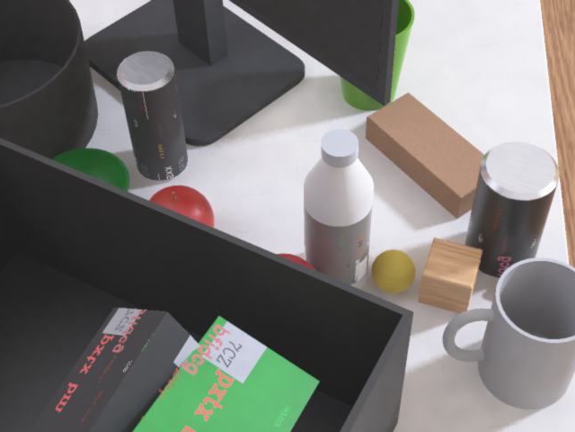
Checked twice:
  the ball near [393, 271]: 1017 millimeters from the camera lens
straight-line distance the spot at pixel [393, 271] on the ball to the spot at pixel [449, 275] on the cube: 58 millimeters
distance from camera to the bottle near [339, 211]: 937 millimeters
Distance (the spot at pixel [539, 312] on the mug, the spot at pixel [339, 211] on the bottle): 231 millimeters
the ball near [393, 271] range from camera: 1017 millimeters
